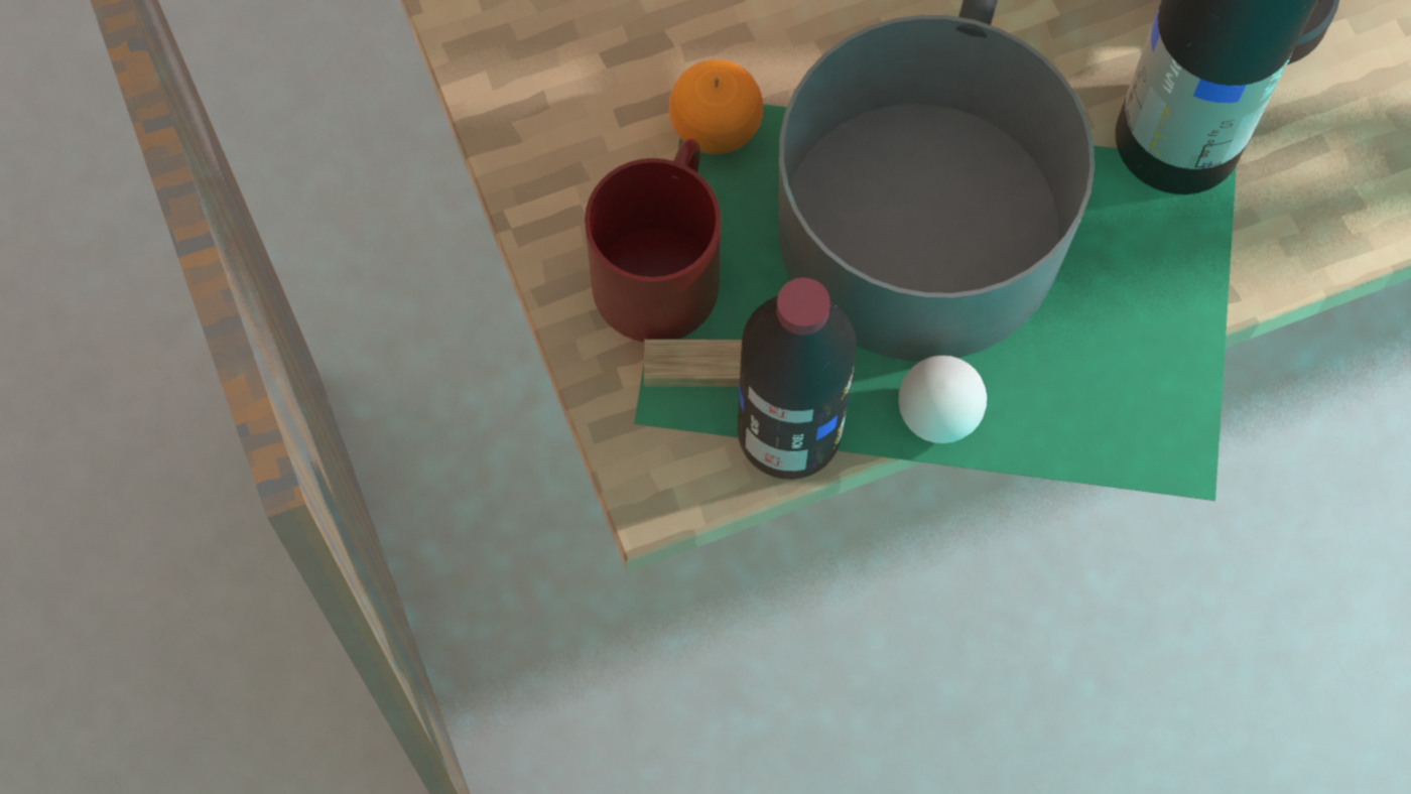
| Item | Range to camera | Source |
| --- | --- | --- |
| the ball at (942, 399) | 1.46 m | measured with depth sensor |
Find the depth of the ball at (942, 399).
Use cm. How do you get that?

Distance from the camera ≈ 146.0 cm, as given
No estimate is needed, so the answer is 146.0 cm.
